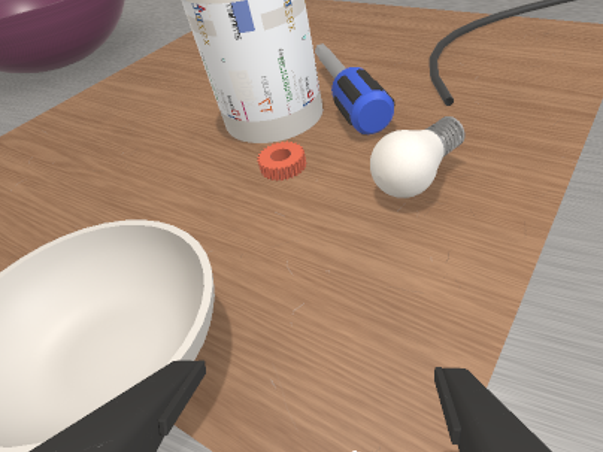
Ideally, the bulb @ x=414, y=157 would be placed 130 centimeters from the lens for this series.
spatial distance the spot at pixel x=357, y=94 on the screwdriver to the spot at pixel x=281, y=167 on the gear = 5.8 centimeters
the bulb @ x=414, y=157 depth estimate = 19.6 centimeters
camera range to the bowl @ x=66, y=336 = 19.1 centimeters
